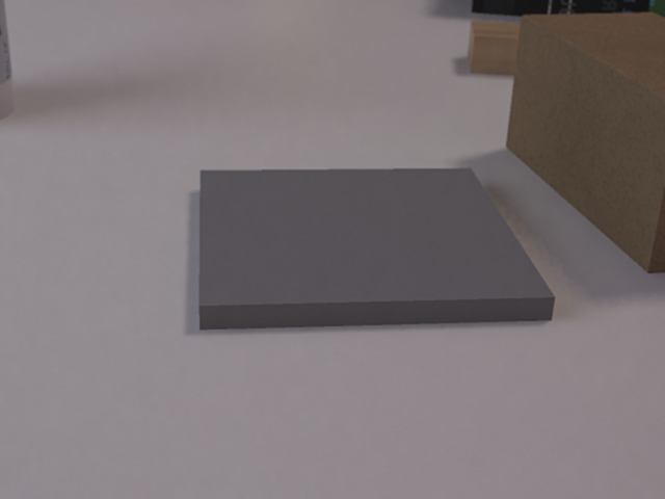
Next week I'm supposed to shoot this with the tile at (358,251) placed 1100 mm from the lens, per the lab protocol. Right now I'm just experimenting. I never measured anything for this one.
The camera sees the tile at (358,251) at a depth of 308 mm.
